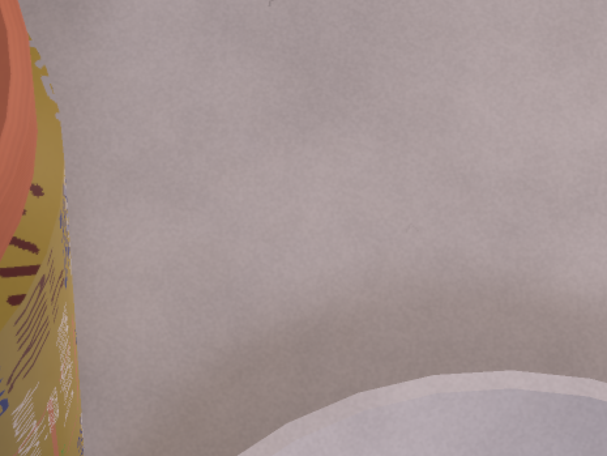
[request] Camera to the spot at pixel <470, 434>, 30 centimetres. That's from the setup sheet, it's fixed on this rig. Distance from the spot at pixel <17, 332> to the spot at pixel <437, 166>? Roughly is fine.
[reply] 15 centimetres
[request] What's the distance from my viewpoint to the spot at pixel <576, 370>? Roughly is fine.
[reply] 32 centimetres
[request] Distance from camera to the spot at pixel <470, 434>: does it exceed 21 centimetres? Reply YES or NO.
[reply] YES
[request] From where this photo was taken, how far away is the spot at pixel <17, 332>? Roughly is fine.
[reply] 19 centimetres
